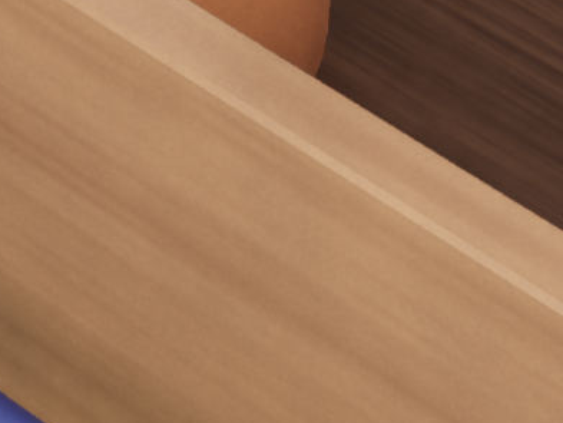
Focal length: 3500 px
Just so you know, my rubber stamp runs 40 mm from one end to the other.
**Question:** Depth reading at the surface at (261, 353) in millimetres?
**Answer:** 513 mm or so.

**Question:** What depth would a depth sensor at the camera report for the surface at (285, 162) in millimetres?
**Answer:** Depth: 481 mm.

